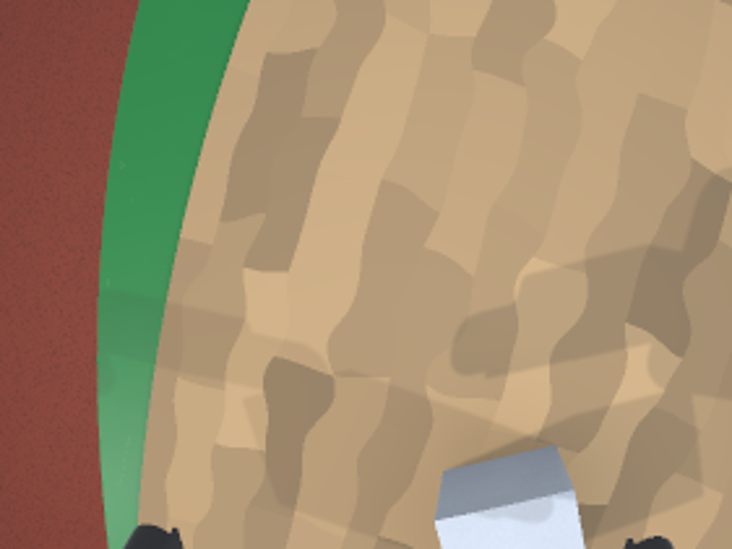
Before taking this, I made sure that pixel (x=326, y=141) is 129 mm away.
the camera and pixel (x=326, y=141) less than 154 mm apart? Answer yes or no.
Yes.
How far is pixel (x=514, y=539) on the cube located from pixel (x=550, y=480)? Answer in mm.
About 14 mm.
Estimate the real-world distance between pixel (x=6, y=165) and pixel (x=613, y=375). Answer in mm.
About 970 mm.
